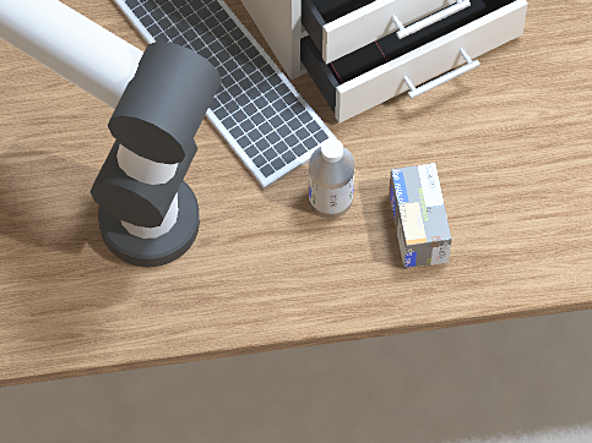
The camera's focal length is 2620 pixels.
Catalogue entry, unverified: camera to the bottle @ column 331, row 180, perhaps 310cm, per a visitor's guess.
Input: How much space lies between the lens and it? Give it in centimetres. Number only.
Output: 362
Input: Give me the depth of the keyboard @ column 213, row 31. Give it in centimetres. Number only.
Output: 384
